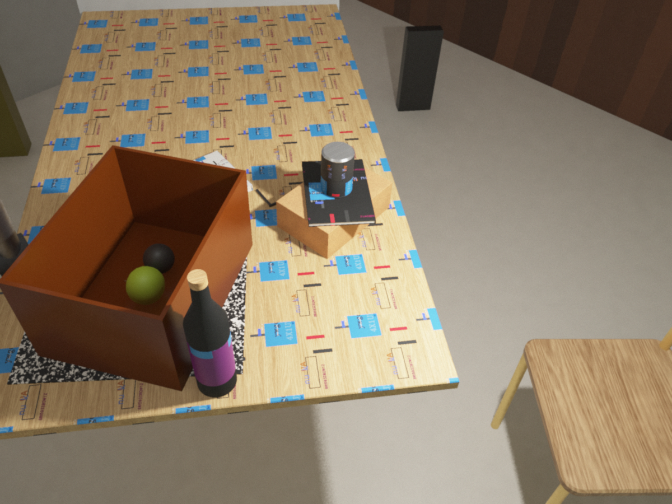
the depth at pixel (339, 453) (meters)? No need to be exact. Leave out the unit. 1.96
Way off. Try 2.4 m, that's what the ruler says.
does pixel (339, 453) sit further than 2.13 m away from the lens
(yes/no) Yes.
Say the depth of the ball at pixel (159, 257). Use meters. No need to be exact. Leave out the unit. 1.59
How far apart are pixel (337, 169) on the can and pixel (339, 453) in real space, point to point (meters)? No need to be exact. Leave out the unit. 1.26
